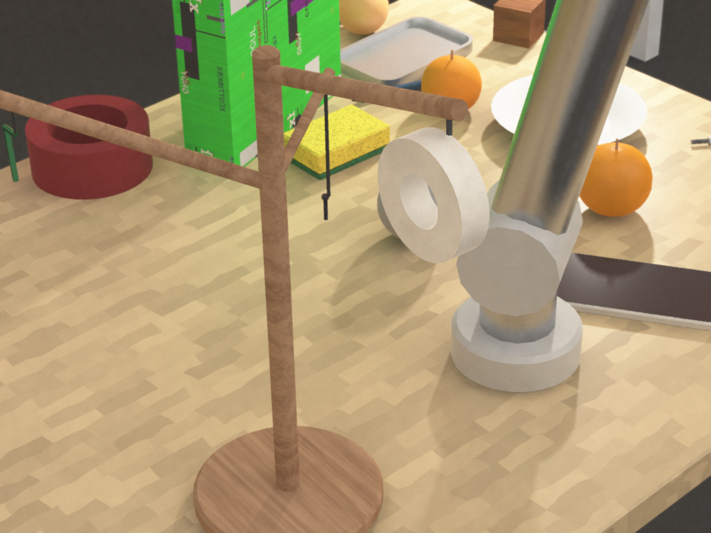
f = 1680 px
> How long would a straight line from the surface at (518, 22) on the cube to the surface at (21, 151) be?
about 74 in
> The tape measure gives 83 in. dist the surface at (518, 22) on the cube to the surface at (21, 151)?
83 in
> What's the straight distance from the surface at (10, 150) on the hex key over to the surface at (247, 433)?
about 14 in
